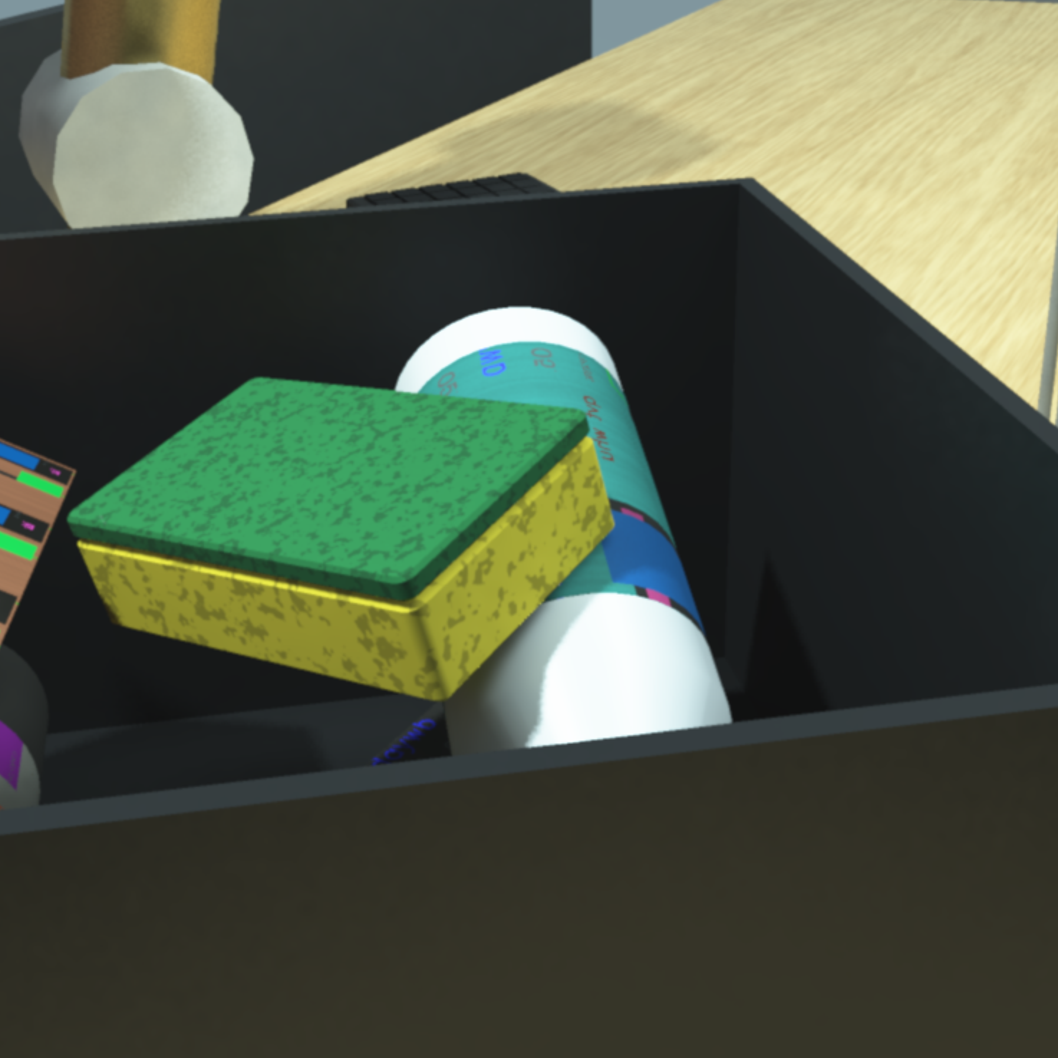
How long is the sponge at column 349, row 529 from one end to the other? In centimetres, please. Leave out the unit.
12
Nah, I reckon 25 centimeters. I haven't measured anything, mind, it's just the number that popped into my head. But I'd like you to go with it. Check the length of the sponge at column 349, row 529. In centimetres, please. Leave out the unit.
12
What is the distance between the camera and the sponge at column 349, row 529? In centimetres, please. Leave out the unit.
36
